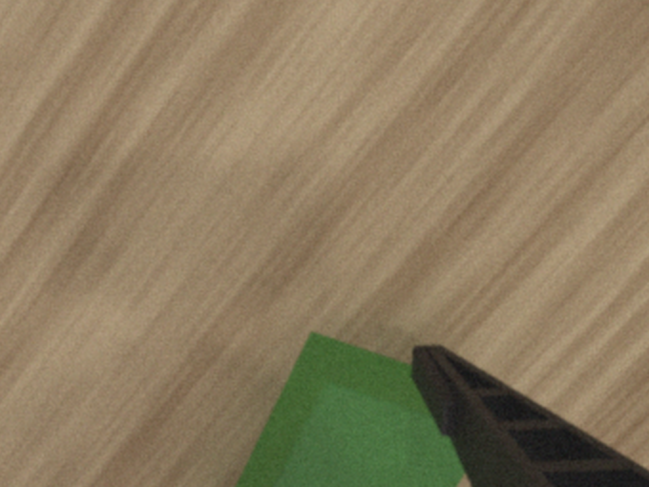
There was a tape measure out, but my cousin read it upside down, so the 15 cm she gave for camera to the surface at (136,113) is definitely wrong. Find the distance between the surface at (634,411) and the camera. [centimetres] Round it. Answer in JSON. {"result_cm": 19}
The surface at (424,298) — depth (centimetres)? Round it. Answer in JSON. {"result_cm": 17}
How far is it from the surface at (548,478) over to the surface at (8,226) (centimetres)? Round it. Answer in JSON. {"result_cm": 12}
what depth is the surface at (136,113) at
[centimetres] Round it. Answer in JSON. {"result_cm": 14}
